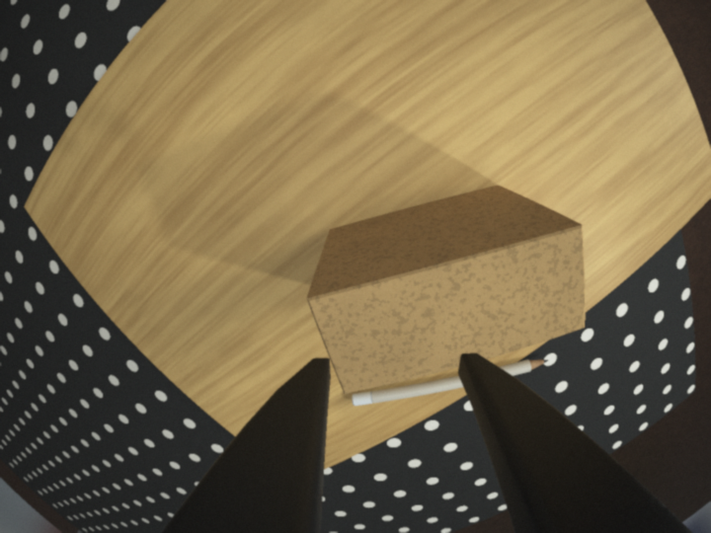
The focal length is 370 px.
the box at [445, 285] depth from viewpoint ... 12 centimetres.
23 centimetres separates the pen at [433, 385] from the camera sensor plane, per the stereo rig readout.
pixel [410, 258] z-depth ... 13 centimetres.
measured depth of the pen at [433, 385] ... 23 centimetres.
